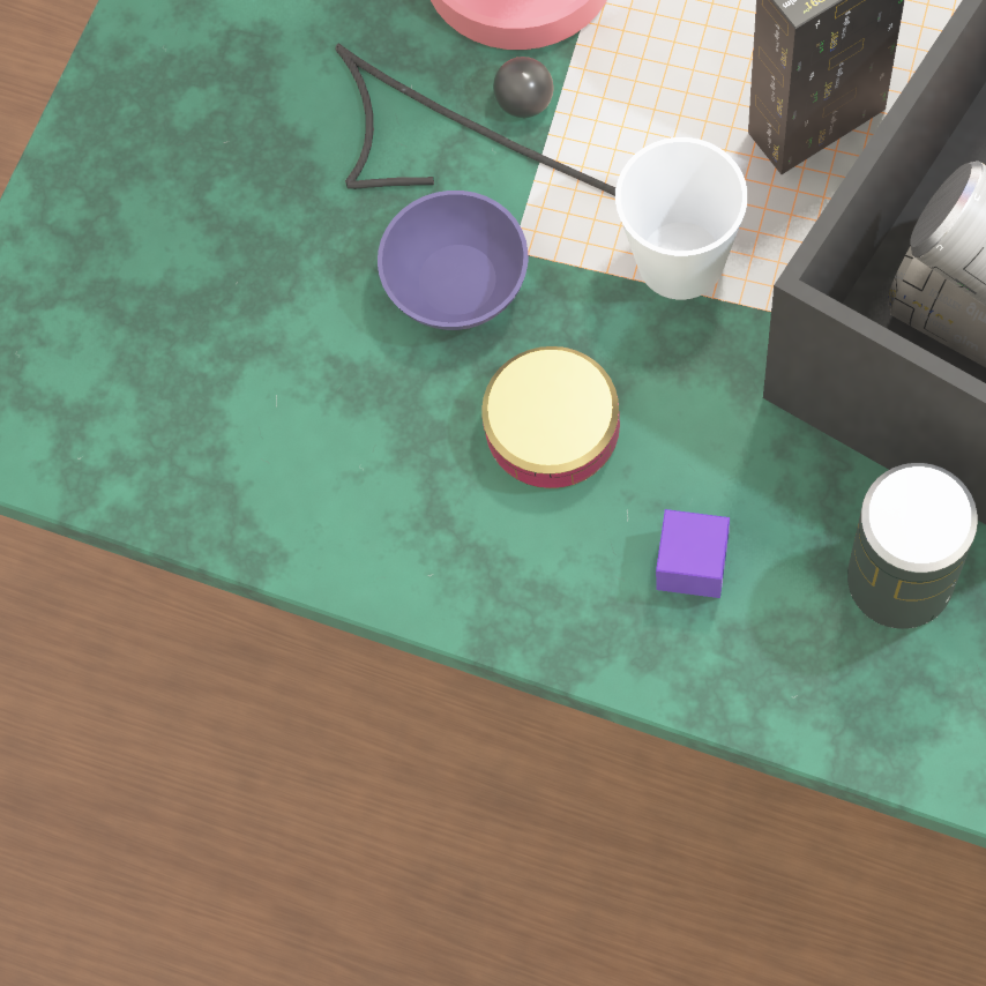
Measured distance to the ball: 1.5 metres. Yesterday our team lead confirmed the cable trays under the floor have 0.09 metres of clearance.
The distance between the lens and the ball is 1.5 metres.
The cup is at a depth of 1.5 metres.
